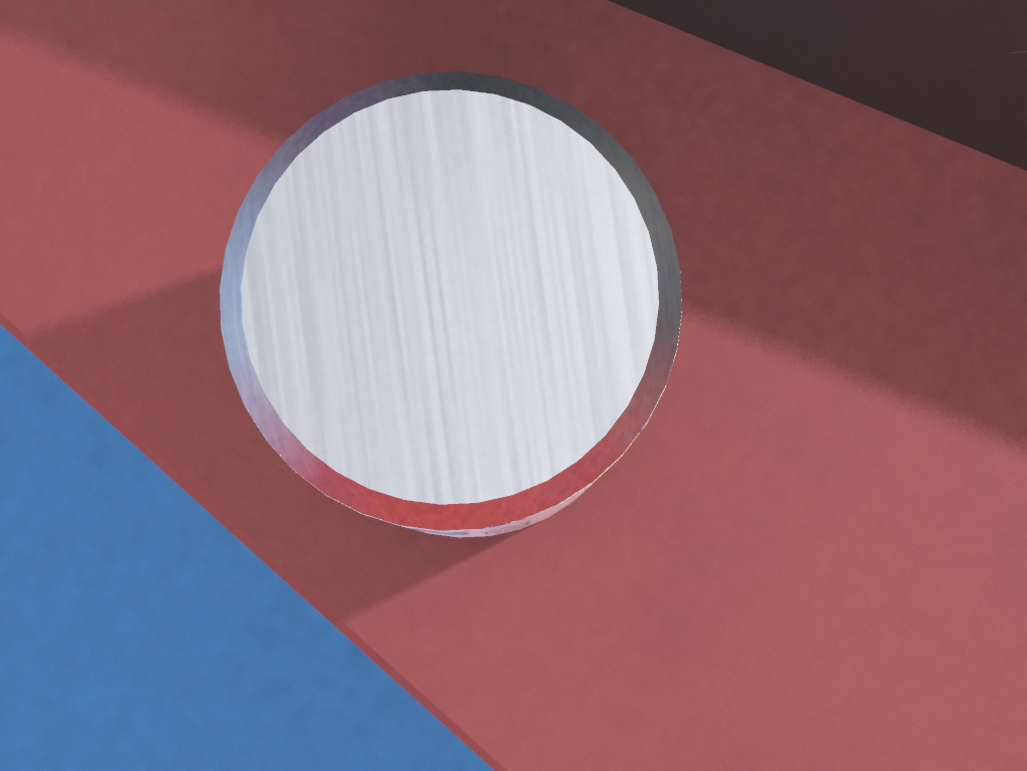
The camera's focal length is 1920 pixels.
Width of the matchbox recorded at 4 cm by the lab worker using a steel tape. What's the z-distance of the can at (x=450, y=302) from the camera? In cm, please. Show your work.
Real span ≈ 7.4 cm
Endpoints: (246, 194), (654, 407)
Span in the image = √((654 - 246)² + (407 - 194)²) = 460 px
Distance from the camera = focal length · real span / span in the image = 1920 · 7.4 / 460 = 30.9 cm
